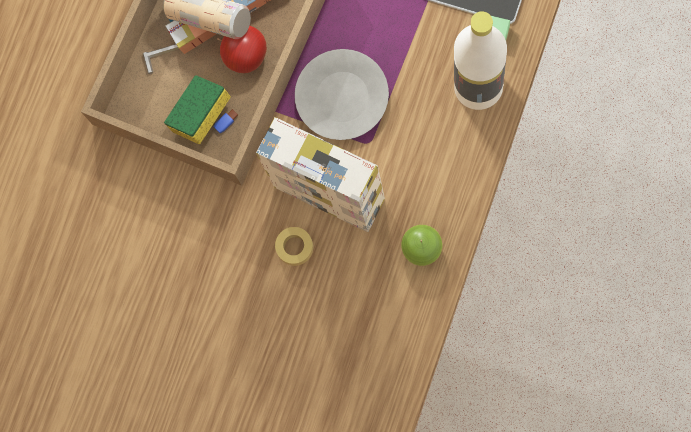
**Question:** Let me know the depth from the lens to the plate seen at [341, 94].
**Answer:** about 2.32m

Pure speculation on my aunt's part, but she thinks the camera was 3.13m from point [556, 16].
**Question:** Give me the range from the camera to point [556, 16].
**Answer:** about 3.1m

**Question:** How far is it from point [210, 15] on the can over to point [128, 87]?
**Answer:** about 0.2m

